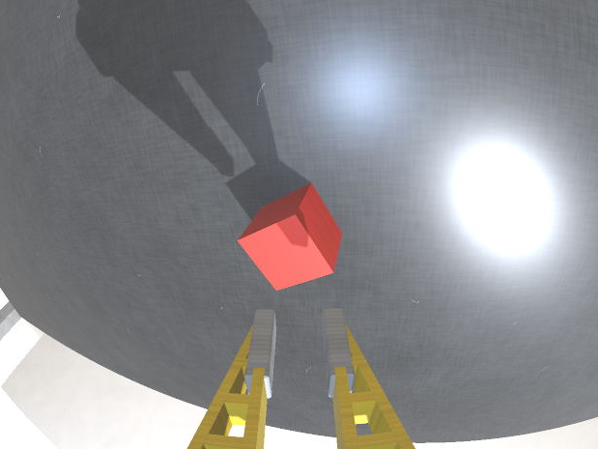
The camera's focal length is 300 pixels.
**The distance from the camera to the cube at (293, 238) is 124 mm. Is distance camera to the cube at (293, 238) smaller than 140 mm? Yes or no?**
Yes

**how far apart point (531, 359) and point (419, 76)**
Around 233 mm

